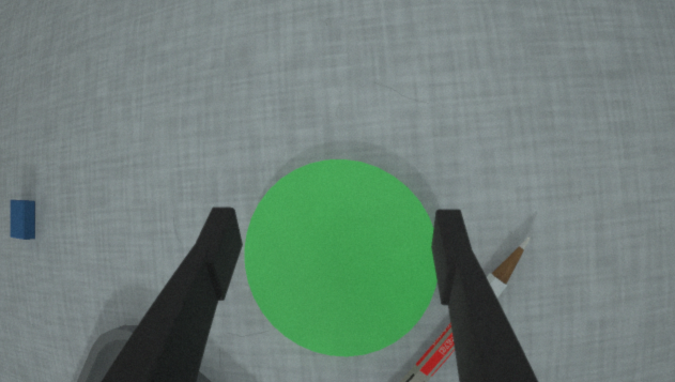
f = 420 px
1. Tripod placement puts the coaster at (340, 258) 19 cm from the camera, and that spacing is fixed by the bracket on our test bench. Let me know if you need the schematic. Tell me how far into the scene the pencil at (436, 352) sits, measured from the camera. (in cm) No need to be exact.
around 17 cm
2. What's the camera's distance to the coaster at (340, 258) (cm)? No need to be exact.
19 cm
